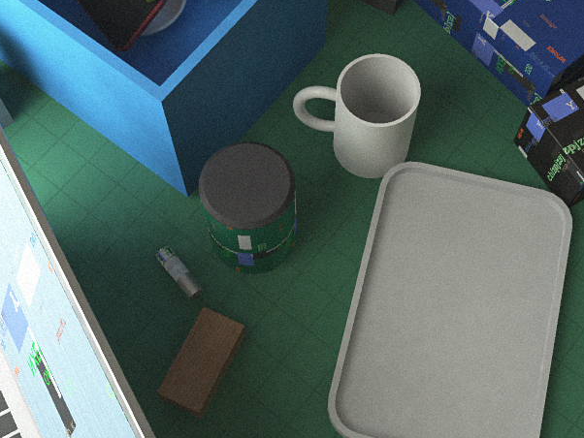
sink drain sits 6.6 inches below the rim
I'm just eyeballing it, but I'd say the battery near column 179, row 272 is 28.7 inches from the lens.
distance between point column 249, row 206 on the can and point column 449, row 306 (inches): 7.9
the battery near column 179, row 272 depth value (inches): 31.2
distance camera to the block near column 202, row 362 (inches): 29.6
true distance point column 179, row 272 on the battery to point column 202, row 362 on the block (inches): 3.3
